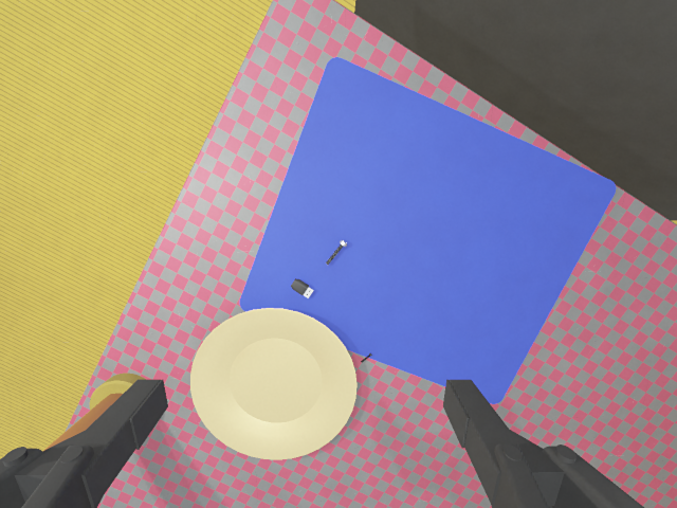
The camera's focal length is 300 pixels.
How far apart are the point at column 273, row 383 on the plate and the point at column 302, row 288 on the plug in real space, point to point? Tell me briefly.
156 millimeters or so.

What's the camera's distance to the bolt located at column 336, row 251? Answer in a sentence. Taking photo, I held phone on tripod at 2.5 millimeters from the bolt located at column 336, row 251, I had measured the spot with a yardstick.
2.5 millimeters can't be right. It looks like about 410 millimeters.

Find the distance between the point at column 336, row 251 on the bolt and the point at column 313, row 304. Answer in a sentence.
The distance is about 86 millimeters.

